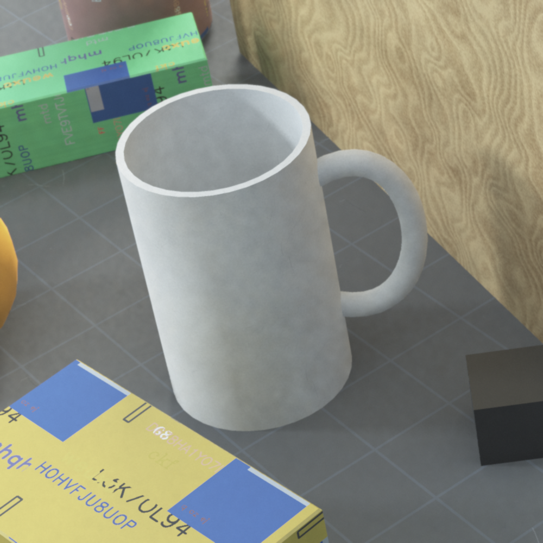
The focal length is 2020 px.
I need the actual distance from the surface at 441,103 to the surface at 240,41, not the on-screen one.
Approximately 8.9 inches
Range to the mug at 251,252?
Approximately 28.6 inches
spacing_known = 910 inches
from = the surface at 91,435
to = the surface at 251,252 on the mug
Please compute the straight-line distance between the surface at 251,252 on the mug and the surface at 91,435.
Roughly 3.7 inches. The 910 inches figure must have the wrong number or unit.
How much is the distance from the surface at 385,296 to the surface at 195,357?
Approximately 3.1 inches
